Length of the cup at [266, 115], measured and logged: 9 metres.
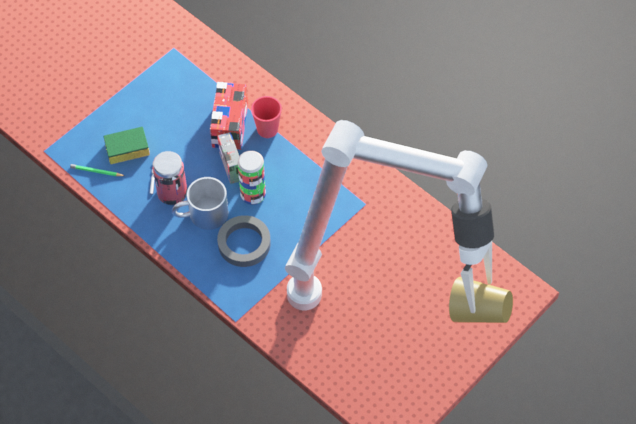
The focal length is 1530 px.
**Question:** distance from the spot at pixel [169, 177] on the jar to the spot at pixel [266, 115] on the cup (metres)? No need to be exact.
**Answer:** Approximately 0.3 metres.

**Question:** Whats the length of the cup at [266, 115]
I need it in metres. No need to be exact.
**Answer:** It looks closer to 0.1 metres, so I'd double-check that 9 metres.

